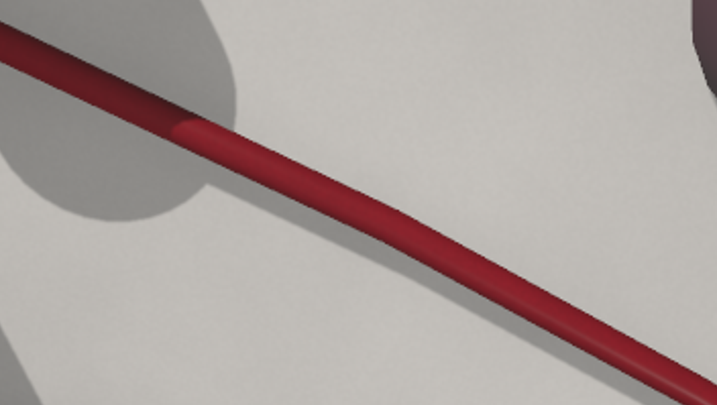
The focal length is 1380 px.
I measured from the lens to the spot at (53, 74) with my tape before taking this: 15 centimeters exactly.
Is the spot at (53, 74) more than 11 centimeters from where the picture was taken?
yes

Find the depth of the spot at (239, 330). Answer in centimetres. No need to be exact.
about 16 centimeters

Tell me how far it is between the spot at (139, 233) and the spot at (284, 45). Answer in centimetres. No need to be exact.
about 3 centimeters

